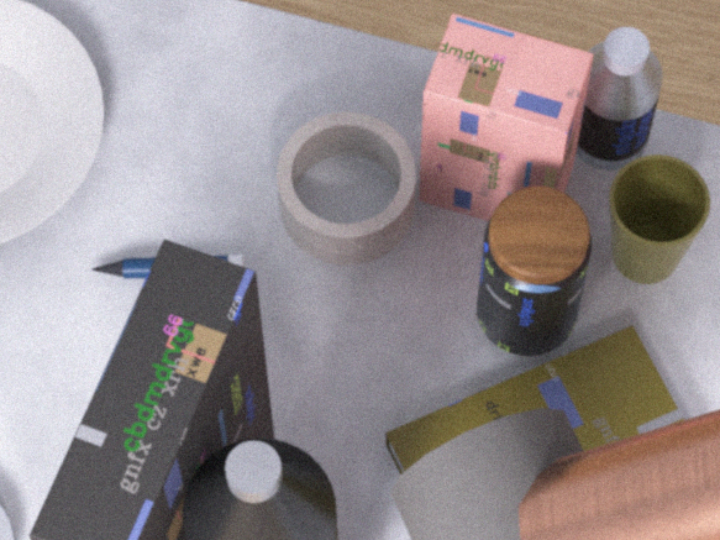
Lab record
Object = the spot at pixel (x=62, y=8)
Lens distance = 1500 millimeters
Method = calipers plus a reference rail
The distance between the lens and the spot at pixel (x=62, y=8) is 1500 millimeters.
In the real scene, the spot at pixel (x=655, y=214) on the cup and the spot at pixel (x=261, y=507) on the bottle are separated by 412 millimeters, point to point.
